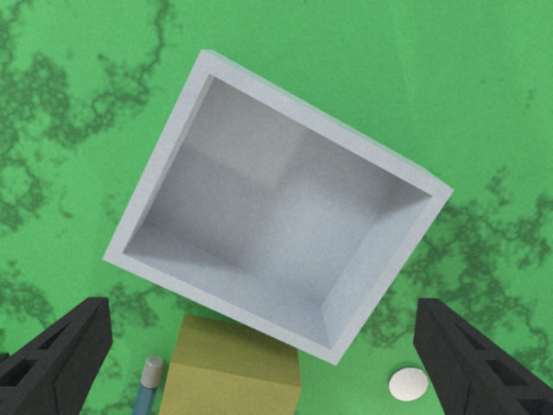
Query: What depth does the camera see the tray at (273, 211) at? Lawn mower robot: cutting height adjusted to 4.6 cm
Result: around 23.2 cm
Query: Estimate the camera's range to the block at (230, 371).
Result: around 21.6 cm
